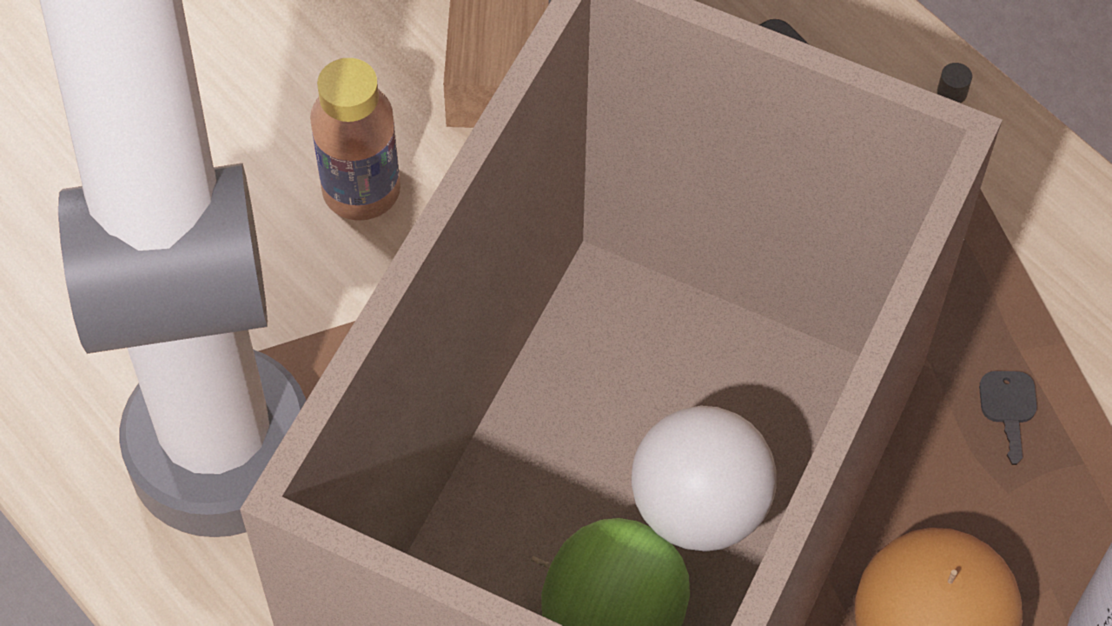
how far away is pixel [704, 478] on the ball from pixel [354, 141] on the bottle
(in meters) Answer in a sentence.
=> From pixel [354, 141] on the bottle to pixel [704, 478] on the ball it is 0.265m.
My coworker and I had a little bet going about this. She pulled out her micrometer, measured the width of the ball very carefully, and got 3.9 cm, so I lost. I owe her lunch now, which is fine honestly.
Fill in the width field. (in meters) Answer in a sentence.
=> The ball has a width of 0.039m.
